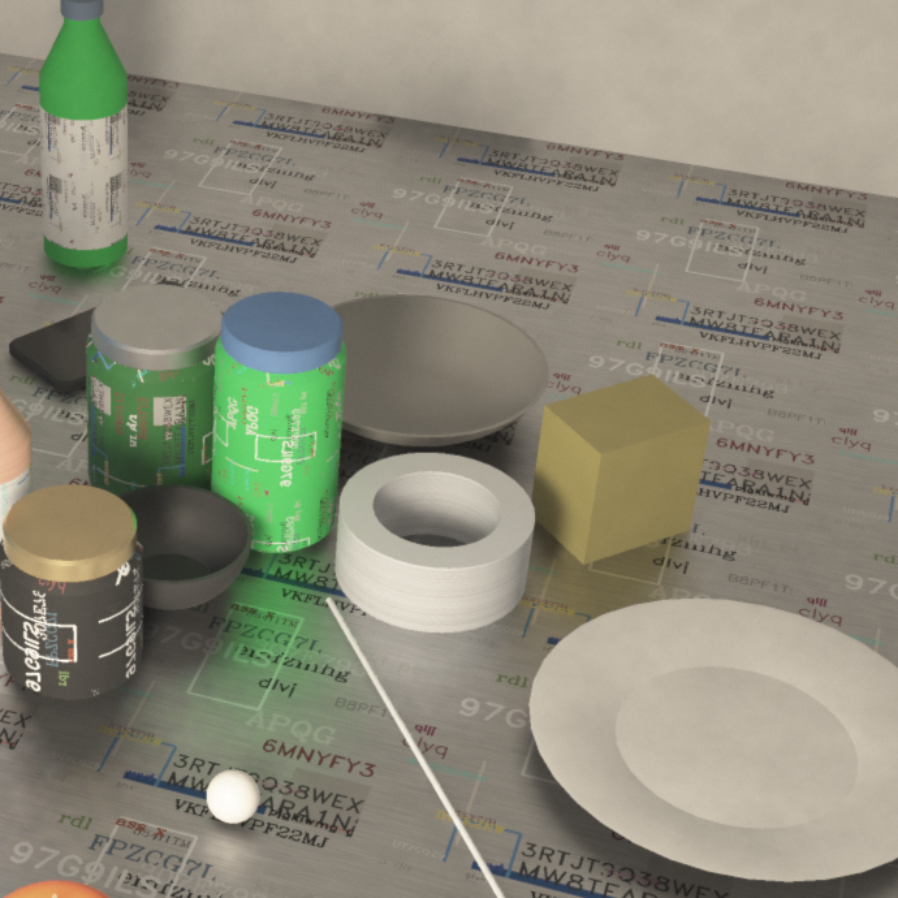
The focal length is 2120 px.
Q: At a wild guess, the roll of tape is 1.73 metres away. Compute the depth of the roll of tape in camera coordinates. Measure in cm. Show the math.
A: True span ~ 11.2 cm
Edge pixels: (337, 529), (529, 555)
Span in the image = sqrt((529 - 337)**2 + (555 - 529)**2) = 194 px
Depth = focal length * true span / span in the image = 2120 * 11.2 / 194 = 122.4 cm
